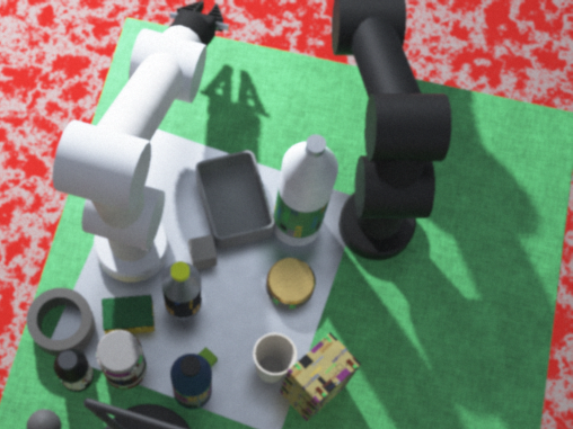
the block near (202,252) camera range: 1.5 meters
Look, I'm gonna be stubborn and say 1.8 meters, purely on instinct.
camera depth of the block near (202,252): 1.5 meters
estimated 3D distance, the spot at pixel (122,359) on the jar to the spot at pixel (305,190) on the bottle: 0.4 meters
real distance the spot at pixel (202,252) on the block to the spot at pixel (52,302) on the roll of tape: 0.3 meters
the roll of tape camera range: 1.5 meters
